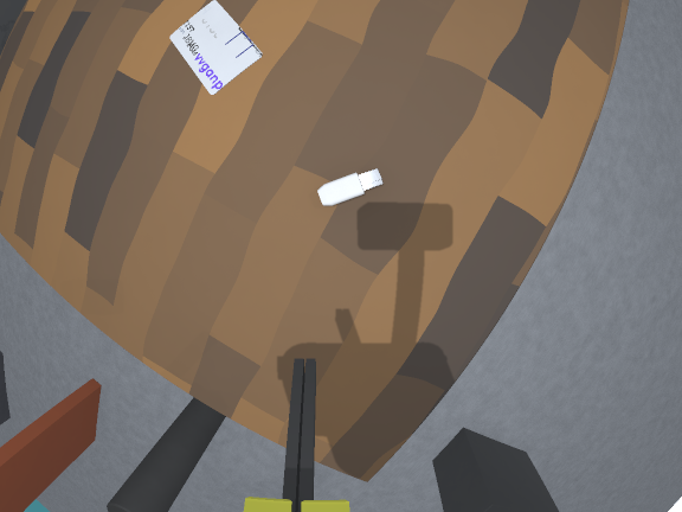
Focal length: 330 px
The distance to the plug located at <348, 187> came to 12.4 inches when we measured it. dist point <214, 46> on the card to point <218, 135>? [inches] 4.5 inches.
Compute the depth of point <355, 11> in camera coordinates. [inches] 11.7 inches.
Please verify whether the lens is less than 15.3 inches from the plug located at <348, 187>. Yes.
